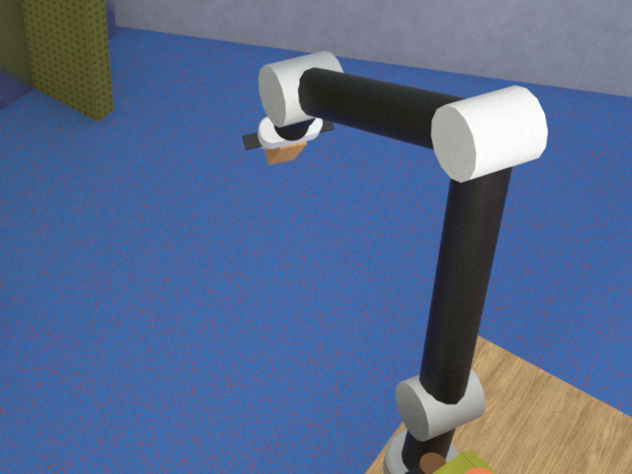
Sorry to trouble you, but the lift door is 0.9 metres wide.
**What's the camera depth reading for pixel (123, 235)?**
~2.84 metres

